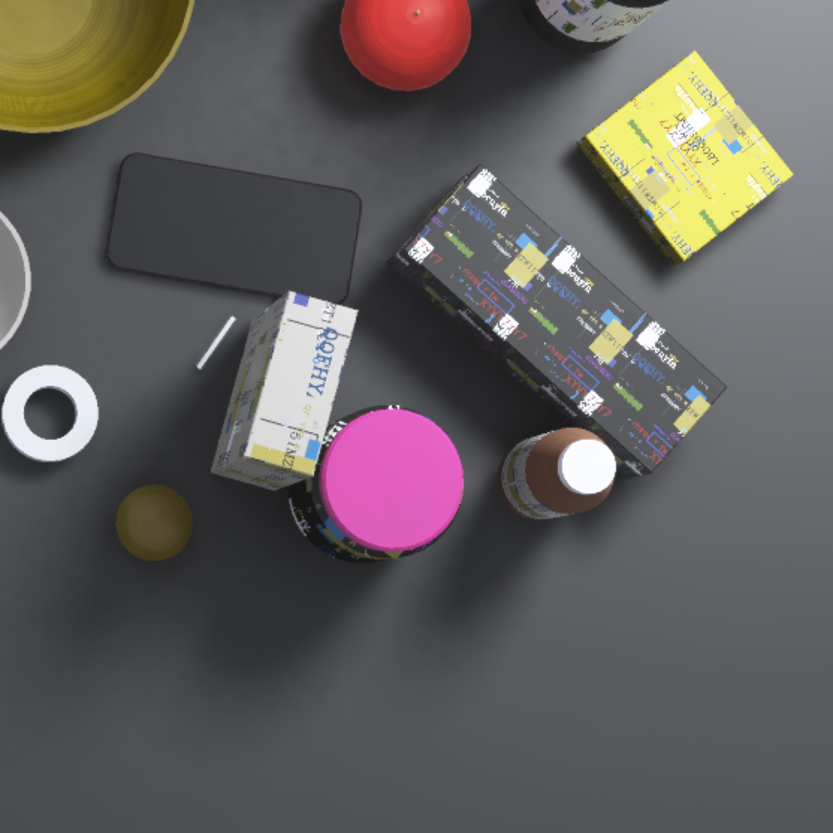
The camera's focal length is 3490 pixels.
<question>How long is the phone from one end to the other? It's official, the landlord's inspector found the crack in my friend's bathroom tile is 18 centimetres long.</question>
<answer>approximately 15 centimetres</answer>
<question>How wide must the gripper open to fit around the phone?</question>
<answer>approximately 7 centimetres</answer>
